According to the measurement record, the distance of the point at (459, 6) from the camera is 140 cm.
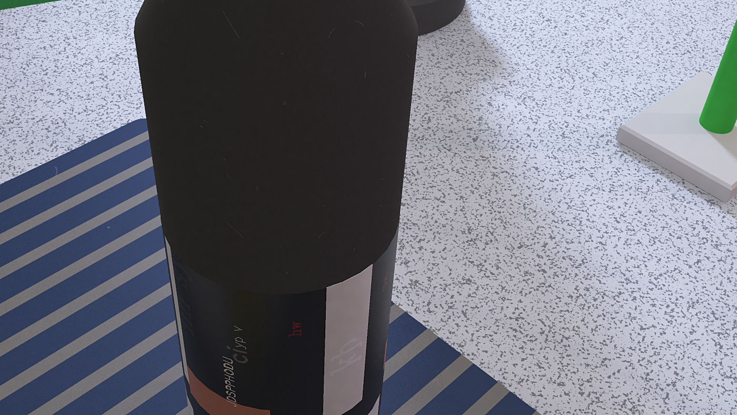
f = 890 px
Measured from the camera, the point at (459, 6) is 140 cm away.
